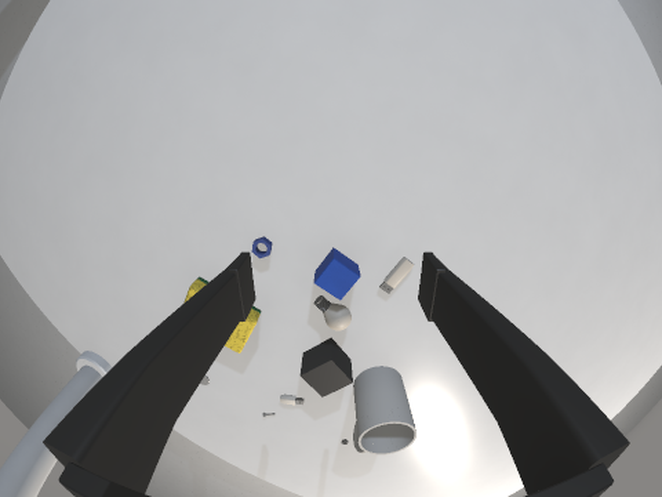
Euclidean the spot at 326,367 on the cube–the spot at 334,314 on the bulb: 6.4 cm
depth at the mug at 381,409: 30.1 cm
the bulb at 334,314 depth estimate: 31.8 cm
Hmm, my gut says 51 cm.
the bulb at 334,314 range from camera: 31.8 cm
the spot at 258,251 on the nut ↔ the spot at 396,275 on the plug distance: 15 cm
